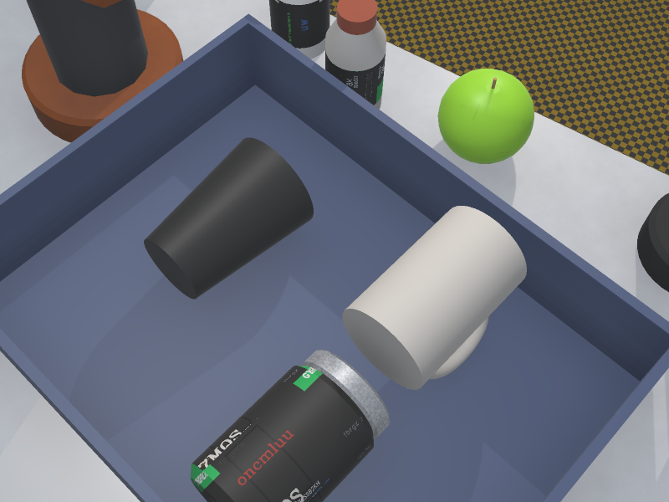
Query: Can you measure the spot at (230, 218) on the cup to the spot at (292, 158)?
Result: 125 mm
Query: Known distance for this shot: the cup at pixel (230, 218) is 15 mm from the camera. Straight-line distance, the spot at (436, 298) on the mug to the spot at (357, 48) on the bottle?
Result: 223 mm
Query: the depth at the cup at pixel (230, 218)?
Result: That 15 mm doesn't fit this picture. I'd estimate 584 mm.
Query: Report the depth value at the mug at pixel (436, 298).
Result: 522 mm
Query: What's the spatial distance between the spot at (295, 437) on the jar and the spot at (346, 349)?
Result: 117 mm
